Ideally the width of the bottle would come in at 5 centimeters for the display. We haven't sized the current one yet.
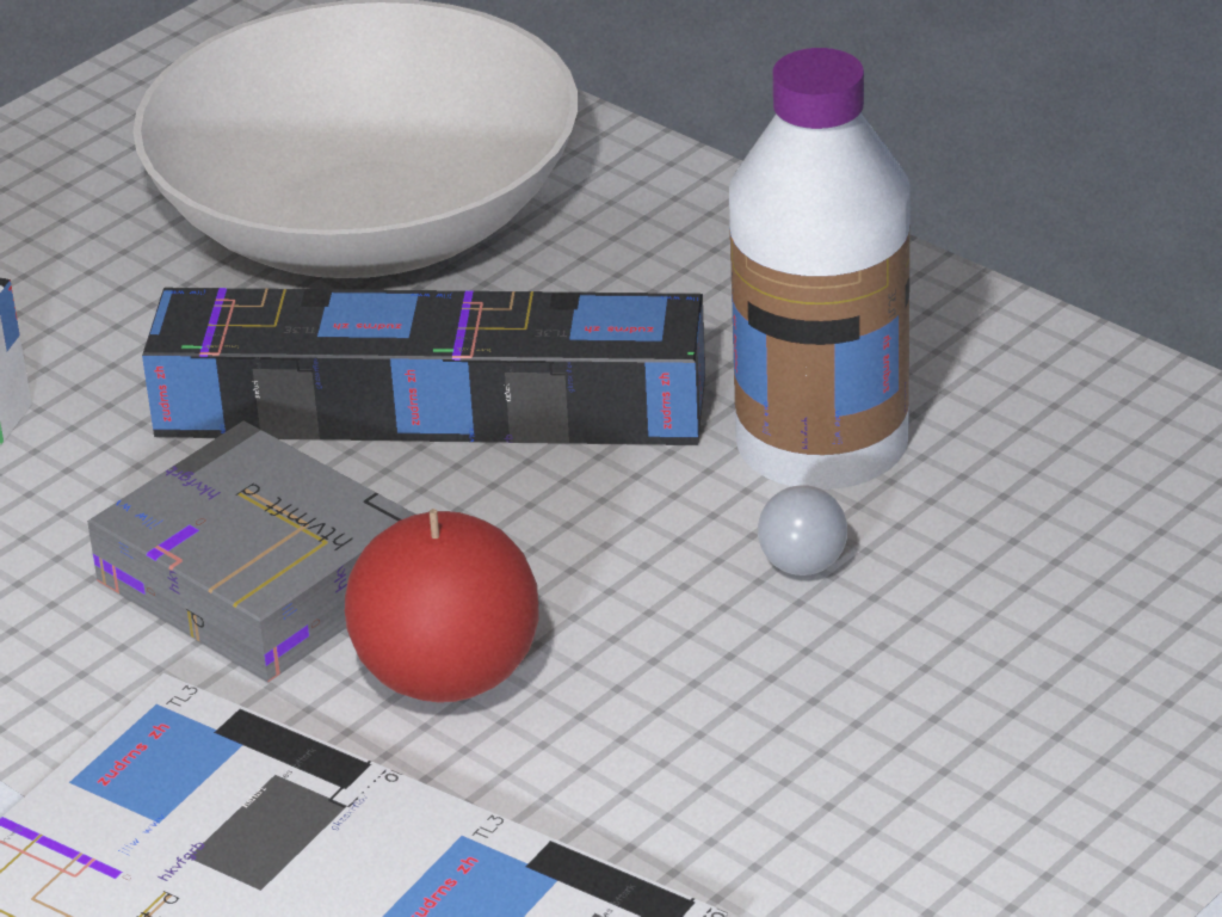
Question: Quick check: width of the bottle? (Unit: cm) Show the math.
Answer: Distance from the camera ≈ 124.1 cm
Edges: (730, 268), (908, 268)
Apparent size = 908 − 730 = 178 px
Focal length ≈ 3670 px
True size = distance from the camera × apparent size / focal length = 124.1 × 178 / 3670 = 6.0 cm
